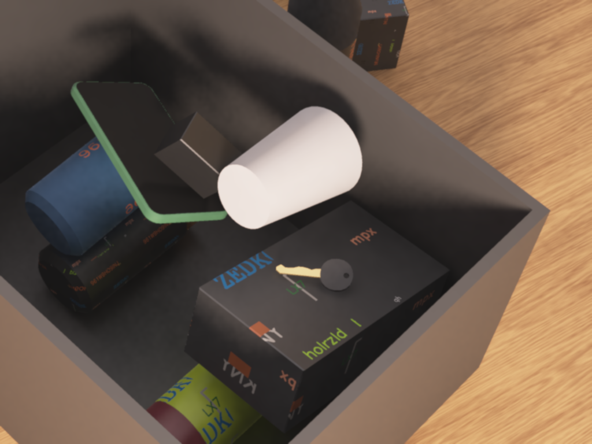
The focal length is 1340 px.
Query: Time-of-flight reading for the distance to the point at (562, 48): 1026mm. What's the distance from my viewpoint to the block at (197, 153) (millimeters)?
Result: 733mm
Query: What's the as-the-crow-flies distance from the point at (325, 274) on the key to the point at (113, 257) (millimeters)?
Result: 148mm
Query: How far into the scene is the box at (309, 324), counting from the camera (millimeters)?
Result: 728mm
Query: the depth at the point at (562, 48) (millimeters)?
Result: 1026mm
